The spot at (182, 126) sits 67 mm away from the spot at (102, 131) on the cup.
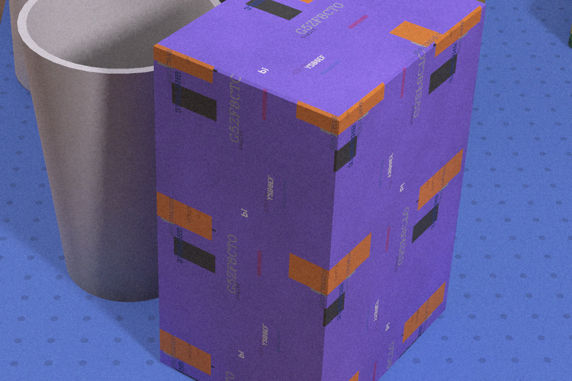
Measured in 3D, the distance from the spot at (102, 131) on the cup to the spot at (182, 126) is 67 mm.
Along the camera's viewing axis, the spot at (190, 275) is 650 mm out.
